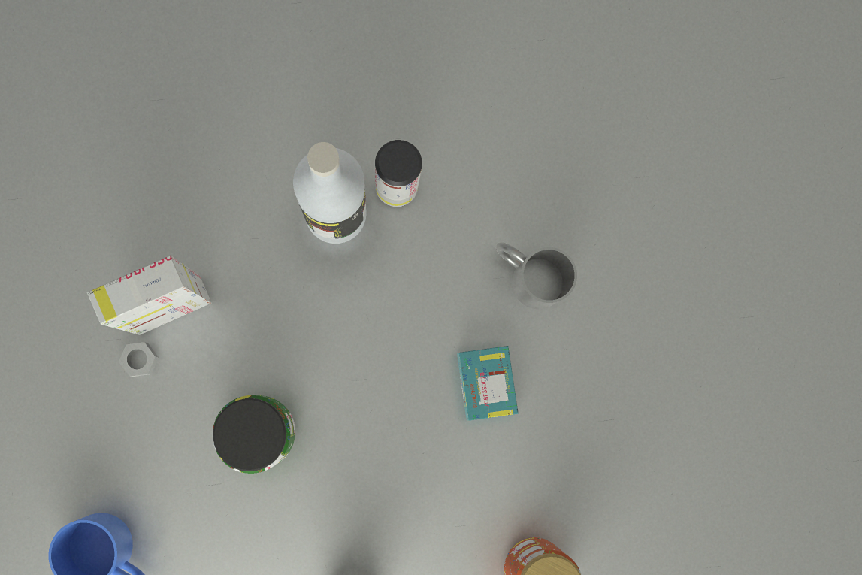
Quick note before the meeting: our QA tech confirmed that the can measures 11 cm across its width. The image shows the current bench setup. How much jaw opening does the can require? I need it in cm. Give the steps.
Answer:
Actual size ~ 11.0 cm (from the question)
No estimate is needed, so the answer is 11.0 cm.
